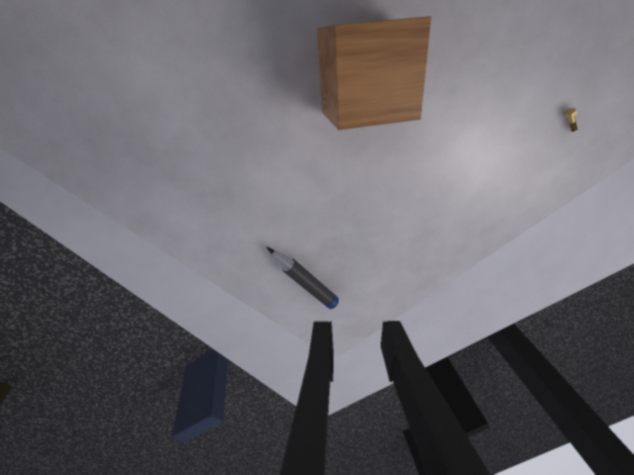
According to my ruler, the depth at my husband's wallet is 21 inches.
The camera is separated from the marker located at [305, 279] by 11.4 inches.
